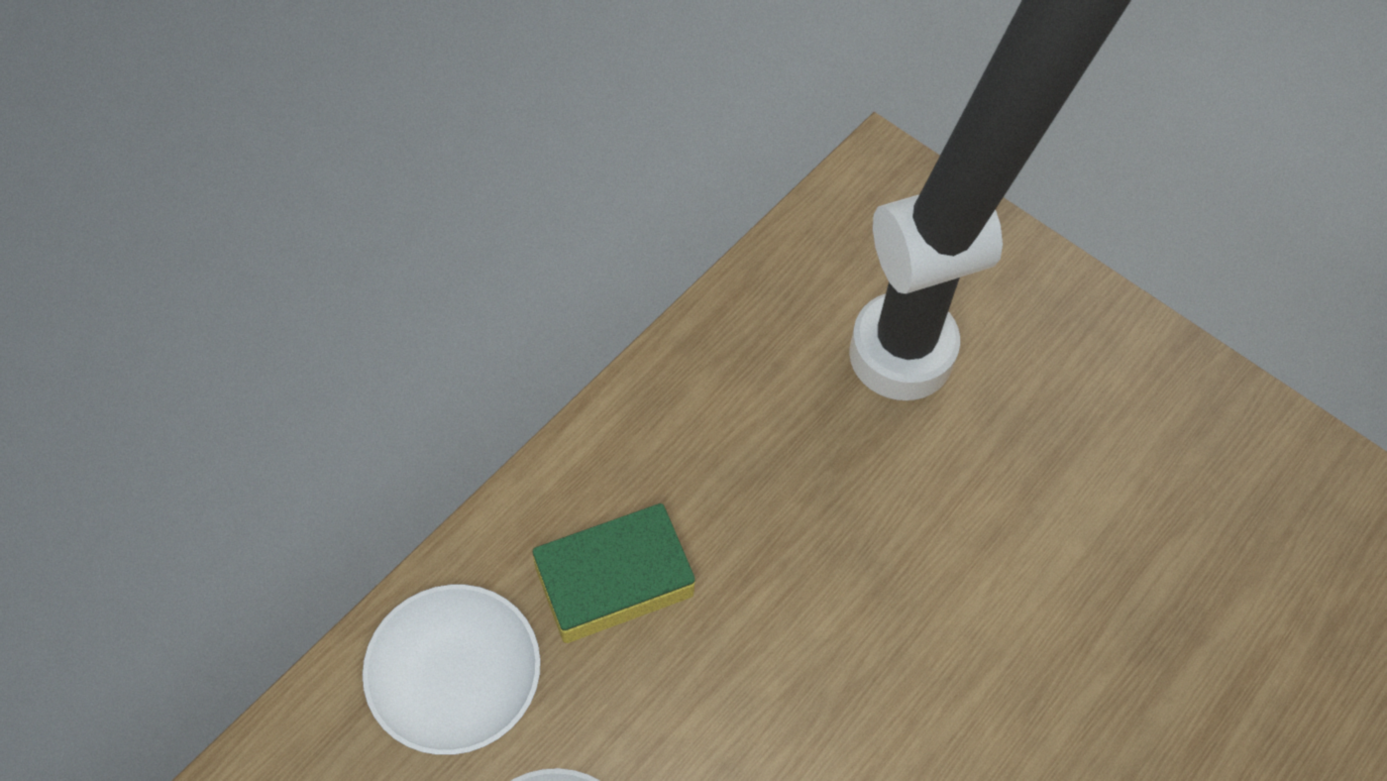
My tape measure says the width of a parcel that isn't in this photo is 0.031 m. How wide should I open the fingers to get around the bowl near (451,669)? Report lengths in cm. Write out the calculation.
Distance from the camera ≈ 96.5 cm
Endpoints: (364, 669), (539, 669)
Size in the image = 539 - 364 = 175 px
Focal length ≈ 1470 px
True size = distance from the camera · size in the image / focal length = 96.5 · 175 / 1470 = 11.5 cm
